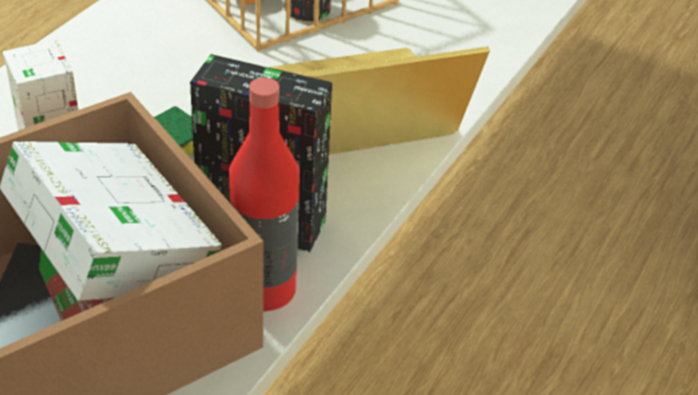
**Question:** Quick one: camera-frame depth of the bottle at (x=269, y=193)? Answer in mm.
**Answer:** 1183 millimetres

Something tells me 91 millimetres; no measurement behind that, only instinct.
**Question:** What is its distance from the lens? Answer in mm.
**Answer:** 1183 millimetres

